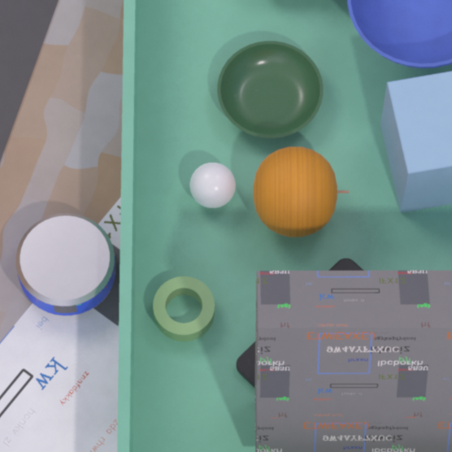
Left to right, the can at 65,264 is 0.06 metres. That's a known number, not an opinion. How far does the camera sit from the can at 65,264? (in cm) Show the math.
Real span = 6.0 cm (your figure)
Edge pixels: (17, 274), (114, 254)
Apparent span = sqrt((114 - 17)^2 + (274 - 254)^2) = 99 px
Focal length: about 2400 px
Depth = focal length * real span / apparent span = 2400 * 6.0 / 99 = 145.5 cm
